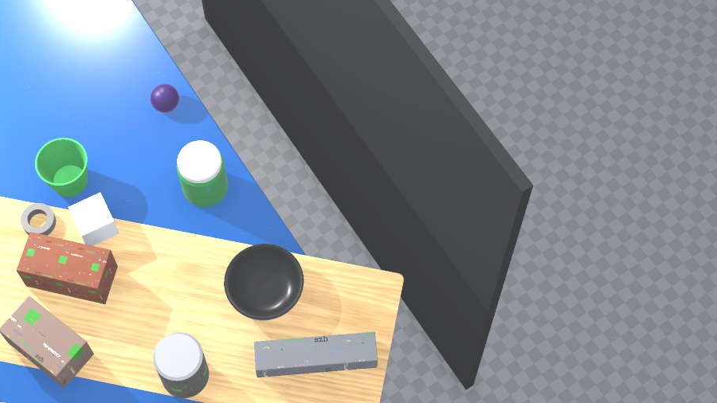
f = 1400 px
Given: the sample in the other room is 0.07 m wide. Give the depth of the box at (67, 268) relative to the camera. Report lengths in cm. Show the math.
Actual size ≈ 9.0 cm
Endpoints: (61, 294), (73, 241)
Apparent size = √((73 − 61)² + (294 − 241)²) = 54 px
Distance = focal length × actual size ÷ apparent size = 1400 × 9.0 ÷ 54 = 233.3 cm
